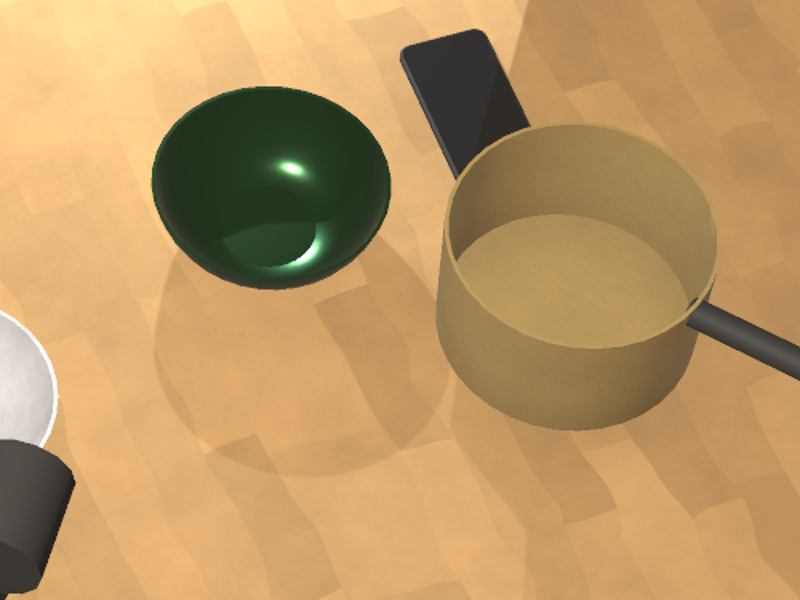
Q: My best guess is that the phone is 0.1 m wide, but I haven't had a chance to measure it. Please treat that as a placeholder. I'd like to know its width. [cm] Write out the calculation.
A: Depth ≈ 297.1 cm
Opposite edges: (426, 115), (506, 77)
Apparent size = √((506 − 426)² + (115 − 77)²) = 89 px
Focal length ≈ 3840 px
True size = depth × apparent size / focal length = 297.1 × 89 / 3840 = 6.9 cm
